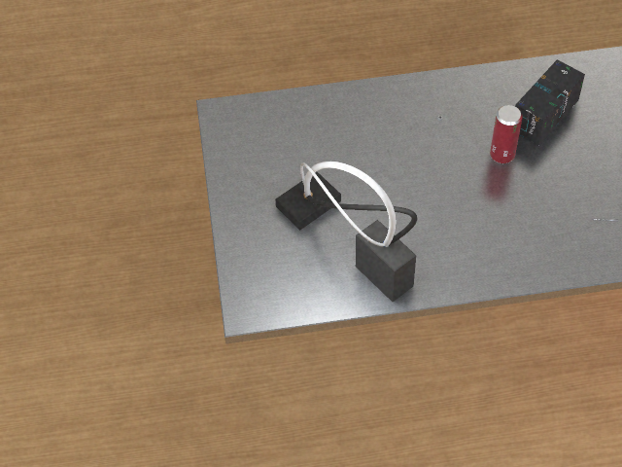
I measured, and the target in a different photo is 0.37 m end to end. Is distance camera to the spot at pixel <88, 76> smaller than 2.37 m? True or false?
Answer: false
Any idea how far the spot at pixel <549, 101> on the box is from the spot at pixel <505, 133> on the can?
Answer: 0.14 m
